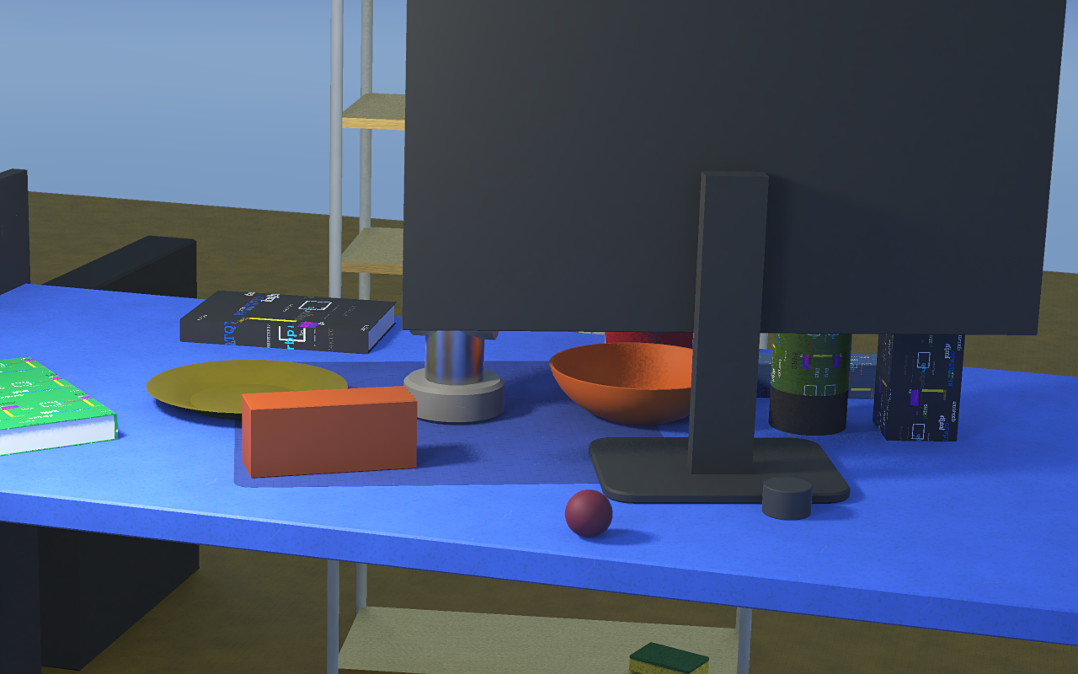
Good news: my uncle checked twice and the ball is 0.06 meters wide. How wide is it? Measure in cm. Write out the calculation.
Physical size = 6.0 cm (from the question)
Answer: 6.0 cm
